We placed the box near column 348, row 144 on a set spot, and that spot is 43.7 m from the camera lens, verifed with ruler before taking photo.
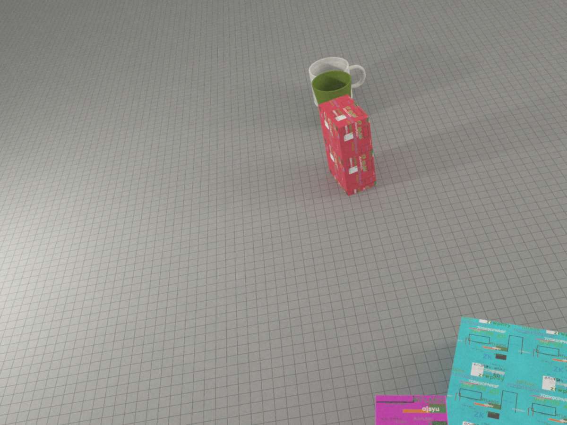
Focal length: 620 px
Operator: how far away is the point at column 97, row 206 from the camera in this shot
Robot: approximately 51.6 in
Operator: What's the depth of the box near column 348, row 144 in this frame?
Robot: It looks closer to 43.7 in, so I'd double-check that 43.7 m.
